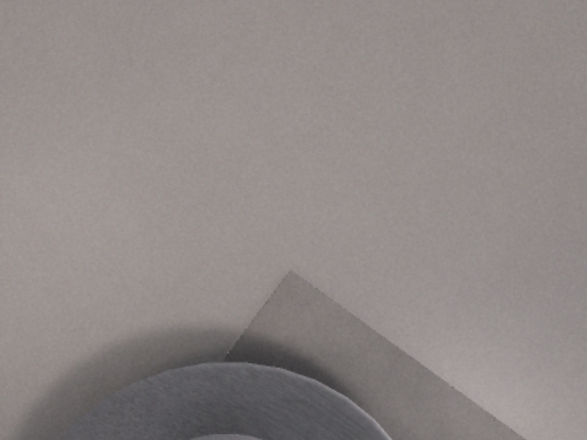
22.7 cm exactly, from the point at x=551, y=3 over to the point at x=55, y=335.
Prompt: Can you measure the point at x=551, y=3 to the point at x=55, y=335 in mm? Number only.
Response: 227

